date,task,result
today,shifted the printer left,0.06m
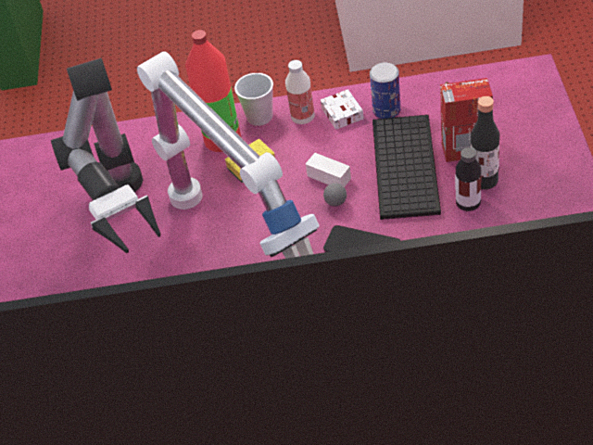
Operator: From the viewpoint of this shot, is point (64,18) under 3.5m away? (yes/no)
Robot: No.
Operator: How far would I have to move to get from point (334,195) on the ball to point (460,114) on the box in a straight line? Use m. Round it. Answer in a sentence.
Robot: They're about 0.3m apart.
